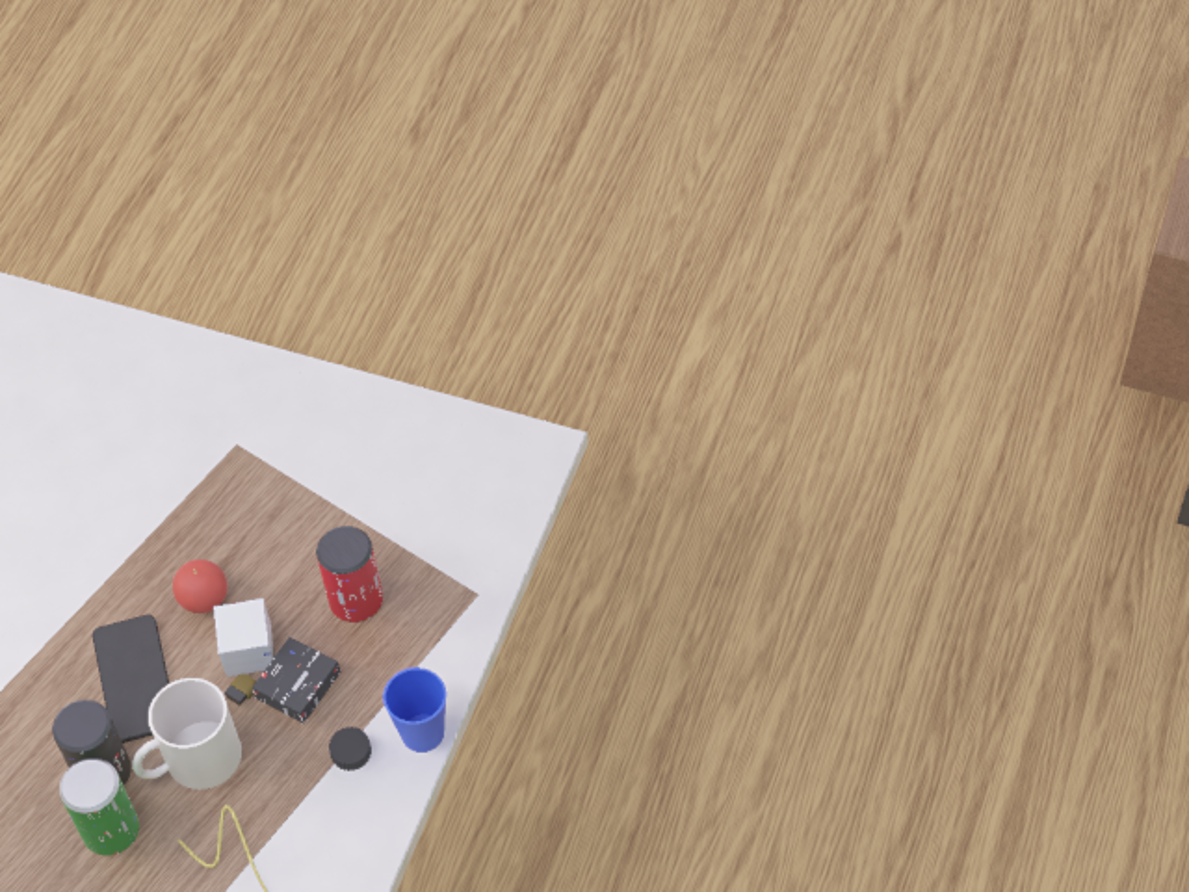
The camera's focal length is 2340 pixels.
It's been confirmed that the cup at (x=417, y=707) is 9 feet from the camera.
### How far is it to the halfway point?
Going by the figure you gave, it's 4.5 feet.

